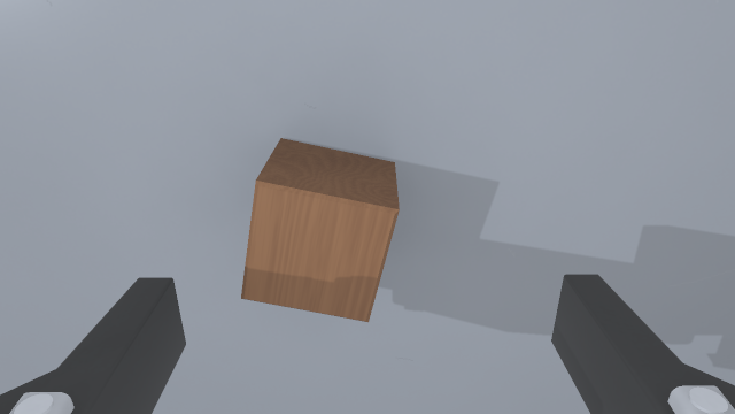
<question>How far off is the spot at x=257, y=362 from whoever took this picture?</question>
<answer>16.3 cm from the camera.</answer>
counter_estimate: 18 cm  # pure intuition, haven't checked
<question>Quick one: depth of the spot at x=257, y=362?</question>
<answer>16.3 cm, roughly.</answer>
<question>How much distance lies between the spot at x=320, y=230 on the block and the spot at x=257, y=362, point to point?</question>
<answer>They're about 7.9 cm apart.</answer>
